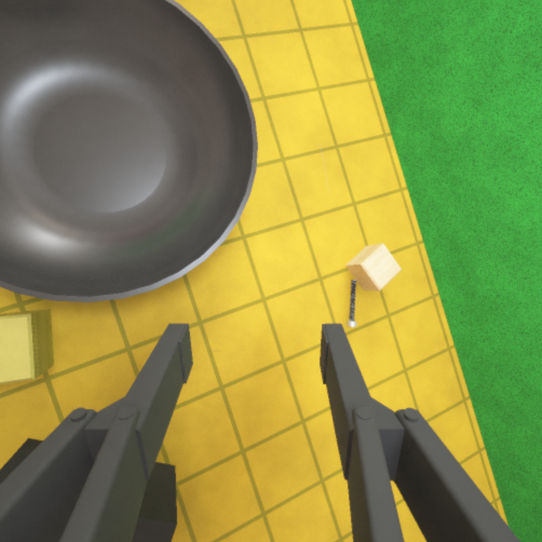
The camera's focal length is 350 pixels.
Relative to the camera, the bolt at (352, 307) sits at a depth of 0.27m.
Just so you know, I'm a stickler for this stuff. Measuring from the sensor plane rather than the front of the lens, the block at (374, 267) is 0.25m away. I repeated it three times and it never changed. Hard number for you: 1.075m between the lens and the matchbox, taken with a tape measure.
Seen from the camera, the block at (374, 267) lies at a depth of 0.25m.
